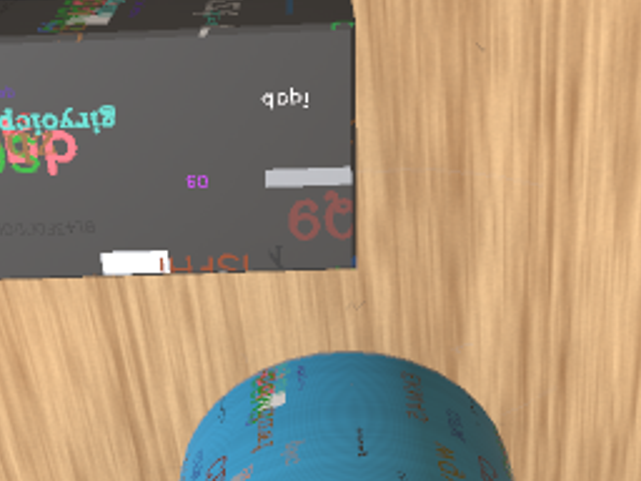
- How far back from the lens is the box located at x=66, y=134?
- 15.4 centimetres
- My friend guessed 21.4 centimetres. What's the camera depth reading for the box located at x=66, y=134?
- 15.4 centimetres
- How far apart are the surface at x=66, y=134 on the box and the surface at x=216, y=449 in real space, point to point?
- 6.3 centimetres
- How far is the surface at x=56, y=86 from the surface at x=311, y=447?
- 6.8 centimetres
